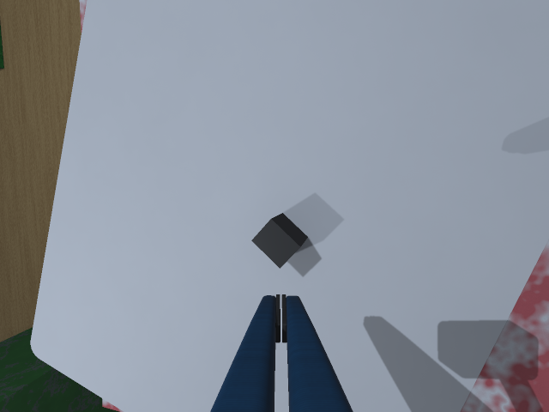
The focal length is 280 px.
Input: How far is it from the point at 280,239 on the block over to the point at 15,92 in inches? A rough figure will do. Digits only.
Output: 75
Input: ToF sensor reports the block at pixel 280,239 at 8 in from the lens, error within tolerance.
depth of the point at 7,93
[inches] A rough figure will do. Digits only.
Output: 57
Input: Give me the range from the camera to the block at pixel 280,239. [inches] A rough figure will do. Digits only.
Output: 8
